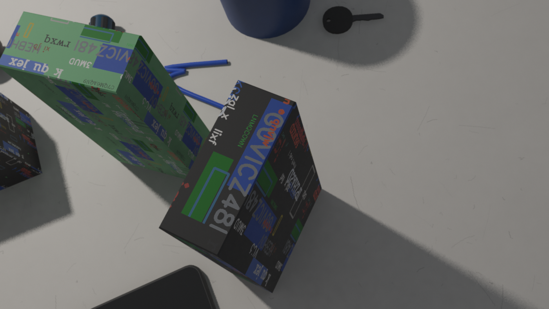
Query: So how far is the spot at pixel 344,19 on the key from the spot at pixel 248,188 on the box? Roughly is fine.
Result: ~27 cm
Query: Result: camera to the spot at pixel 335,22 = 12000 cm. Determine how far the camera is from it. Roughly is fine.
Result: I think there's been a mix-up: it looks like 52 cm, not 12000 cm.
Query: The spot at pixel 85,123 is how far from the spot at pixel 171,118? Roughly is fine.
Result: Close to 7 cm.
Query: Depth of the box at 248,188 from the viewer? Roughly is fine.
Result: I'd say 30 cm.
